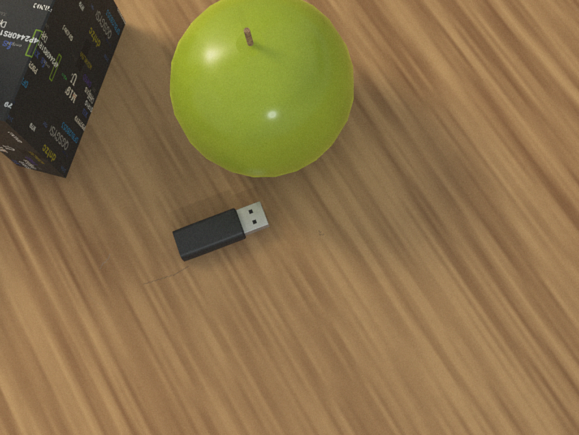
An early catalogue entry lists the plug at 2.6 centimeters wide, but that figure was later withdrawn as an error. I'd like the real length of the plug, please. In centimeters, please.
4.2 centimeters
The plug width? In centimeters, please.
1.5 centimeters
